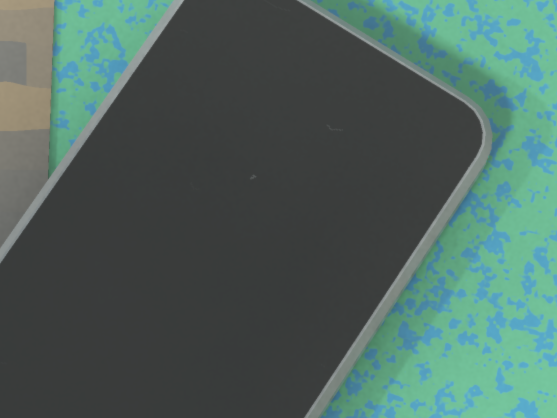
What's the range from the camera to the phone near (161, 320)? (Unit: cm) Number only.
56.7
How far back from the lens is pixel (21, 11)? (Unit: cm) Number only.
59.3
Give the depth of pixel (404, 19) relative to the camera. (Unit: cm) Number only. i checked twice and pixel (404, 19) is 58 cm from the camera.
58
